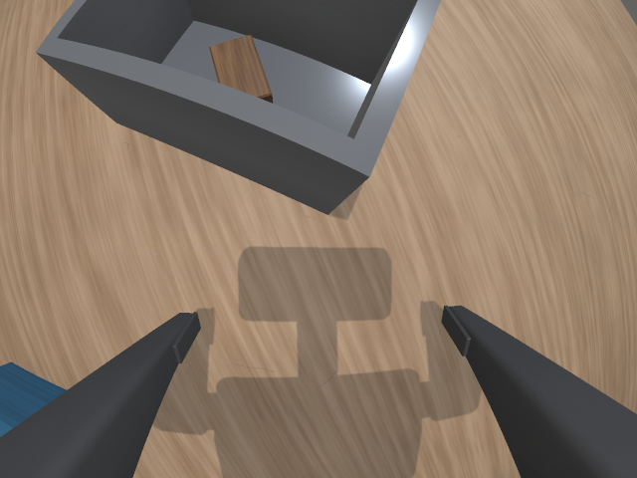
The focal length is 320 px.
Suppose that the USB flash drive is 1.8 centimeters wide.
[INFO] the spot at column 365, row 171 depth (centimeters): 7.5
